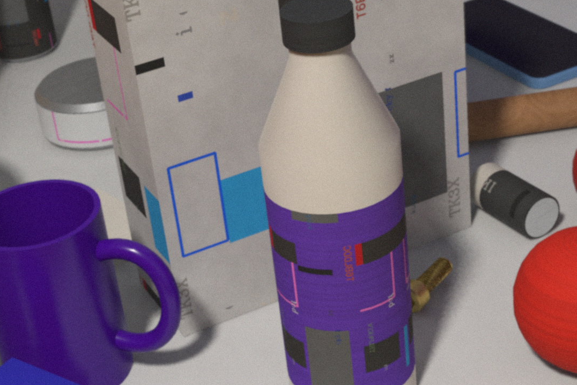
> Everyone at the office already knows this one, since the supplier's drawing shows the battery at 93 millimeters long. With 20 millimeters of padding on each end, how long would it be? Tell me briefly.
That would be 133 millimeters.
